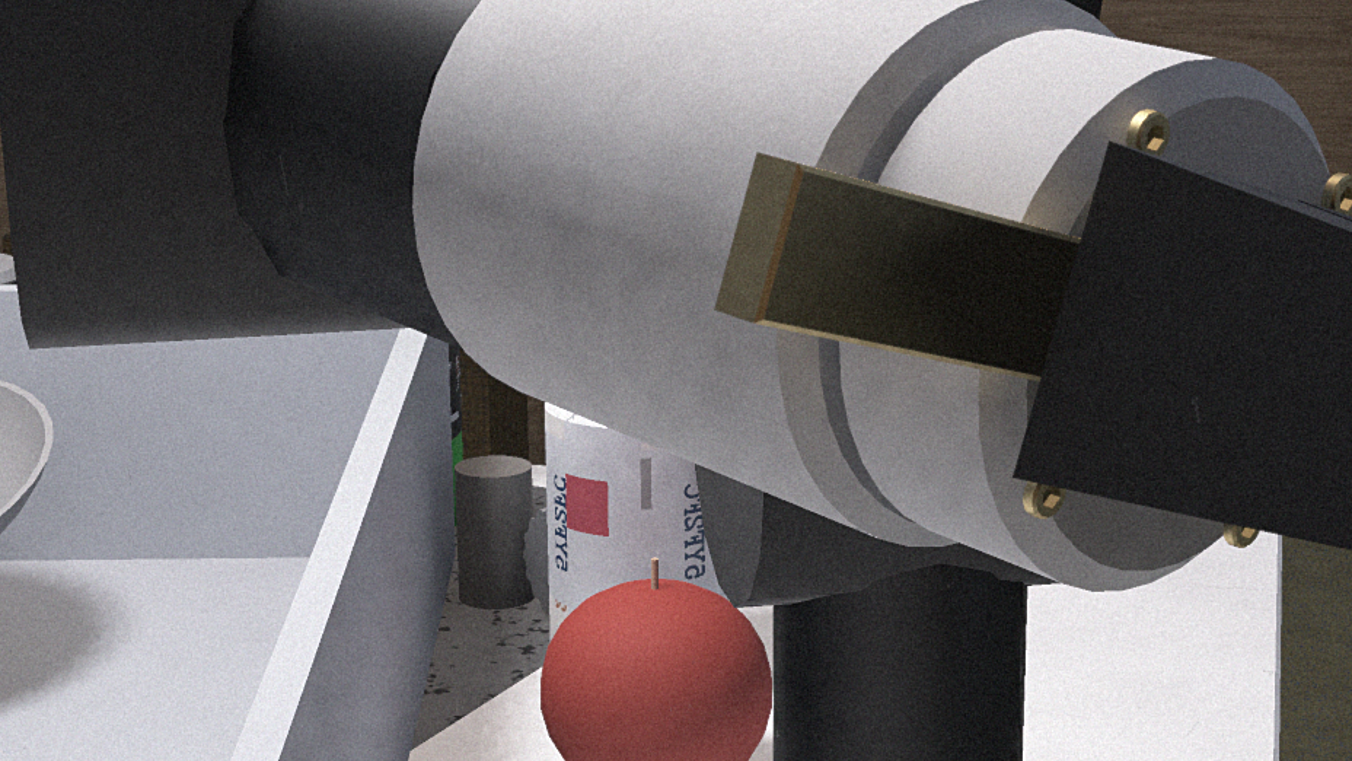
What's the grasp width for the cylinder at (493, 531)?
It's about 27 millimetres across.
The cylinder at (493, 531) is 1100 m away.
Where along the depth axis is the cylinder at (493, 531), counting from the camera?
About 1064 millimetres, going by the photo. Is 1100 m a typo?
